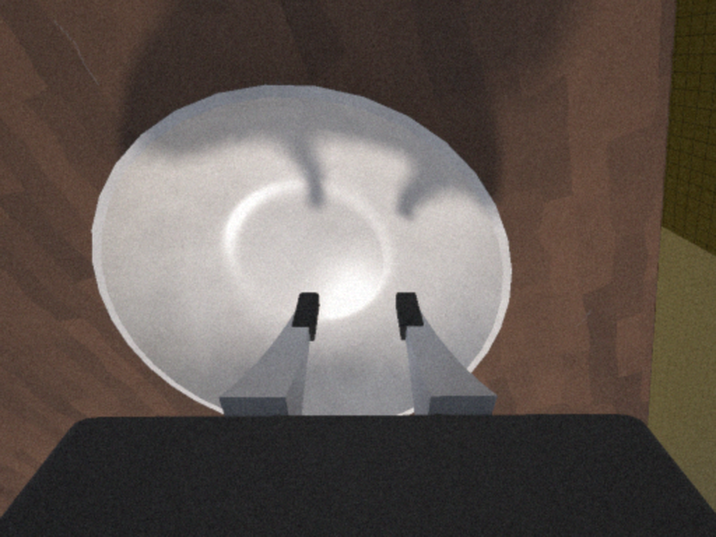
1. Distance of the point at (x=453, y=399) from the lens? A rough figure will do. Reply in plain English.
Its depth is about 8 centimeters.
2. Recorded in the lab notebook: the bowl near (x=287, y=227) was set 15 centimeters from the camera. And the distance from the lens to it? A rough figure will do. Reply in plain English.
15 centimeters from the camera.
